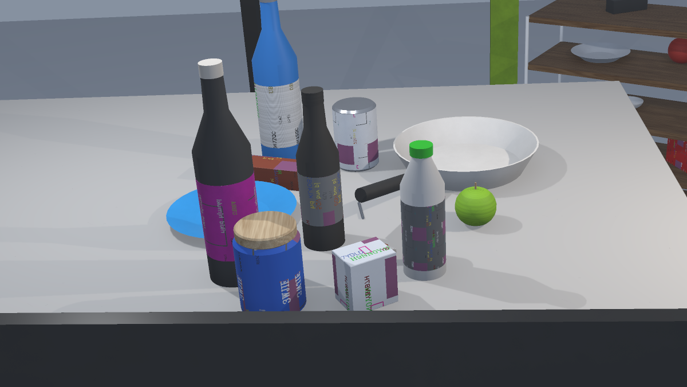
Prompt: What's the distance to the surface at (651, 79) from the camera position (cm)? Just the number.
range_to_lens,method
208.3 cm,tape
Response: 208.3

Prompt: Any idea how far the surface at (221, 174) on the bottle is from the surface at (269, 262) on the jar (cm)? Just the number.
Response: 11.6

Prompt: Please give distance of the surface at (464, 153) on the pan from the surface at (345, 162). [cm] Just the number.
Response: 17.9

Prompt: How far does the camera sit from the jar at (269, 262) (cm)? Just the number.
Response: 92.3

